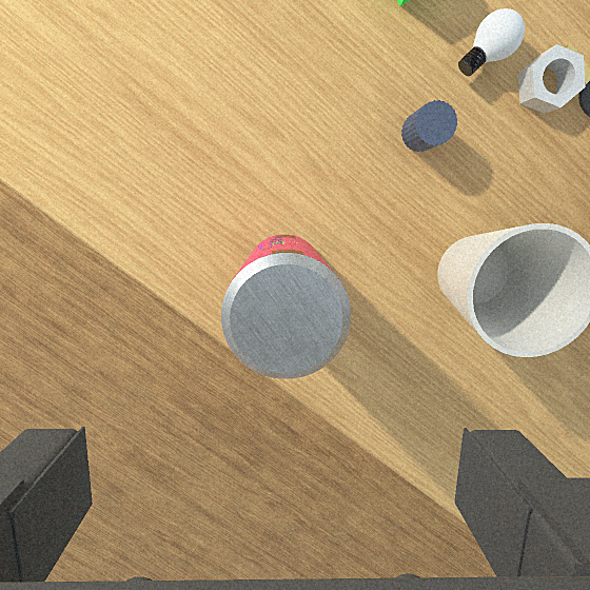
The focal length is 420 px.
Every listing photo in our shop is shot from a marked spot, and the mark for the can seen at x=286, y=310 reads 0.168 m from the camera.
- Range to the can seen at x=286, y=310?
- That's given as 0.168 m.
